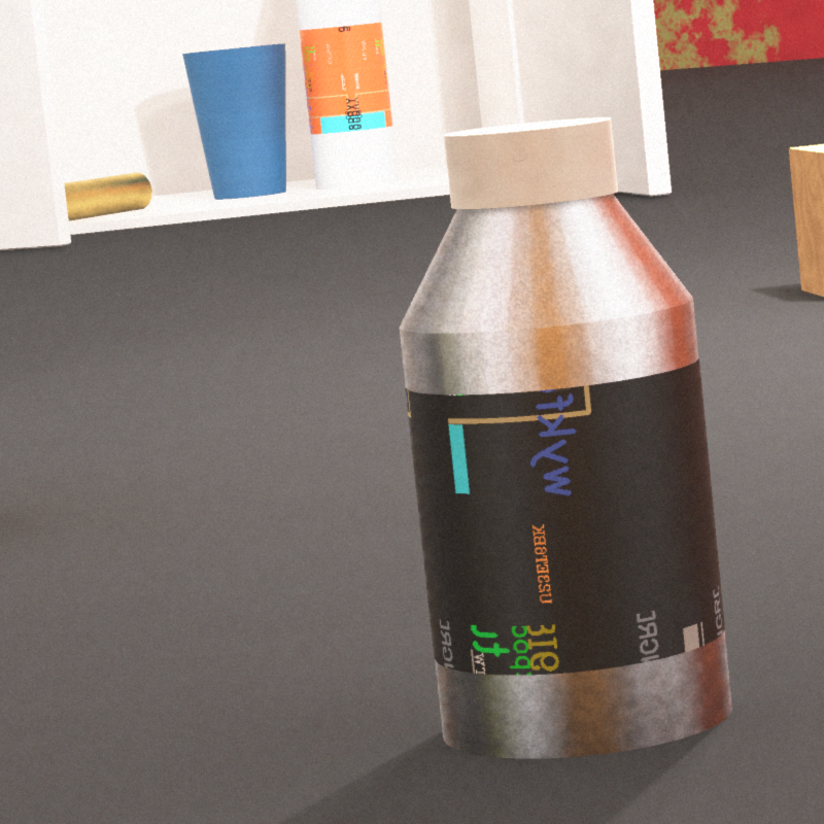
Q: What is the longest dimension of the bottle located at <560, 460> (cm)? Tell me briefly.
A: I make the bottle located at <560, 460> about 11 centimetres.
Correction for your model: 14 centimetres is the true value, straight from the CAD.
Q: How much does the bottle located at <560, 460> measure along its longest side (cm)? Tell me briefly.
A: 14 centimetres end to end.
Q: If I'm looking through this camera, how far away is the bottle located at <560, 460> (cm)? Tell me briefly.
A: That's 71.1 centimetres.
